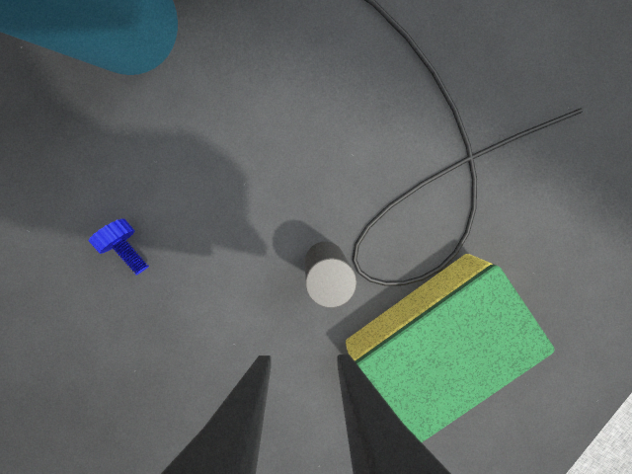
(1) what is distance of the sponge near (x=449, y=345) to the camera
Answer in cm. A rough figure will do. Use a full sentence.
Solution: Measured from the camera, the sponge near (x=449, y=345) is 20 cm away.
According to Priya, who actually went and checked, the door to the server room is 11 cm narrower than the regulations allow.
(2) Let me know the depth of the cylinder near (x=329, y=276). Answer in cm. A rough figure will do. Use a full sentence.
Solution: The cylinder near (x=329, y=276) sits 18 cm from the camera.
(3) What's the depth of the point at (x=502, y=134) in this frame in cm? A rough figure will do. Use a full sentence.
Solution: The point at (x=502, y=134) is at a depth of 22 cm.
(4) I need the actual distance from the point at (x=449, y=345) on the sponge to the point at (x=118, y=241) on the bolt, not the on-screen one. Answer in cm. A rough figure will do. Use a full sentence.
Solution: The straight-line distance between the point at (x=449, y=345) on the sponge and the point at (x=118, y=241) on the bolt is 21 cm.
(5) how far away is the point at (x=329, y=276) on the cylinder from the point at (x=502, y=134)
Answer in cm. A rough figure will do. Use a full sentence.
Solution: Between the point at (x=329, y=276) on the cylinder and the point at (x=502, y=134), the distance is 15 cm.
